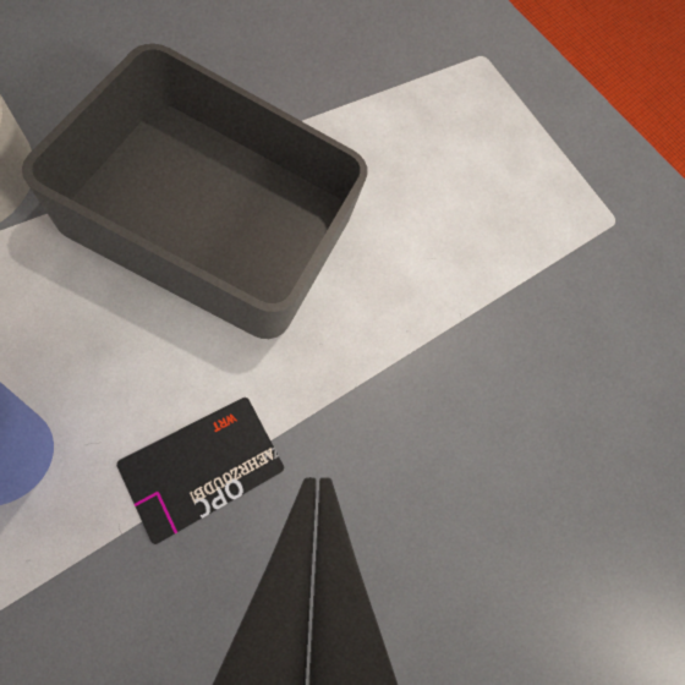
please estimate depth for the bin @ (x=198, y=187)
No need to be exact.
roughly 13 in
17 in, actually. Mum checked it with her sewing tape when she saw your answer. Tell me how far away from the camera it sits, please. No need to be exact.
17 in
